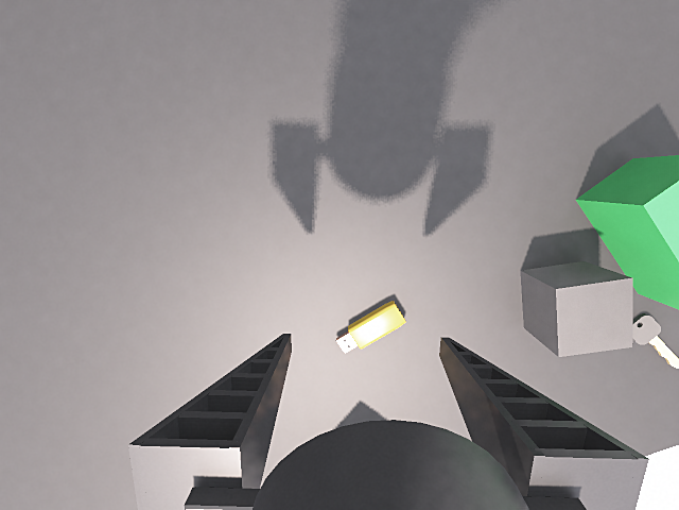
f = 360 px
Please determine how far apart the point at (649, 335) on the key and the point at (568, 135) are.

approx. 15.5cm

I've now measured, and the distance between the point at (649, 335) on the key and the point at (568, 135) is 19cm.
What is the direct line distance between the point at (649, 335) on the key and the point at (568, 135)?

19cm

